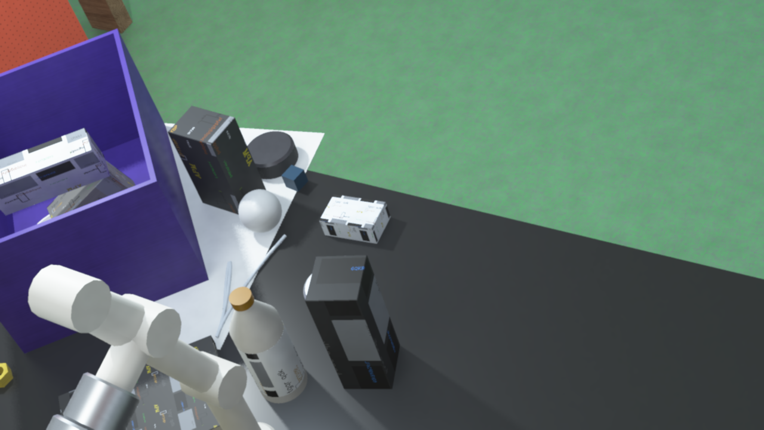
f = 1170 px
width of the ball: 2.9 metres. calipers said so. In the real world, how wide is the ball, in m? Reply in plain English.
That 2.9 metres doesn't fit this picture. I'd estimate 0.07 metres.
